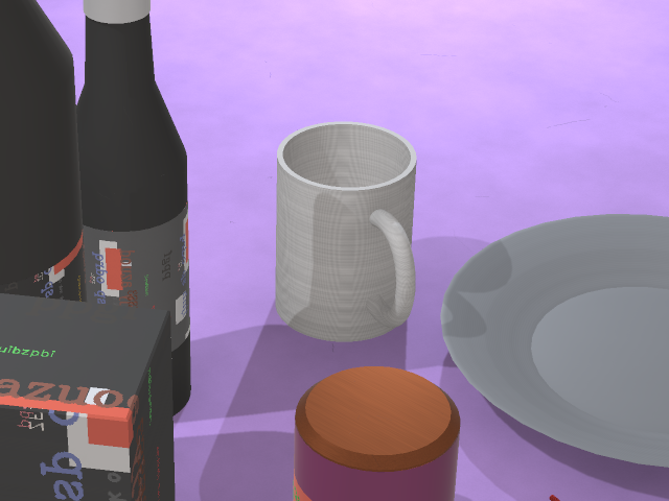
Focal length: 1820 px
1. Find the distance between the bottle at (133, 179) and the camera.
Around 32.8in.
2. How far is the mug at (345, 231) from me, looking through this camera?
That's 36.9in.
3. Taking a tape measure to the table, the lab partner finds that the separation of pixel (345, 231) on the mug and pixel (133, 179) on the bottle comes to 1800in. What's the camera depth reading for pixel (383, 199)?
Close to 36.7in.
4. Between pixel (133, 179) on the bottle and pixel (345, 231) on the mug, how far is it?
I think there's been a mix-up: it looks like 5.7in, not 1800in.
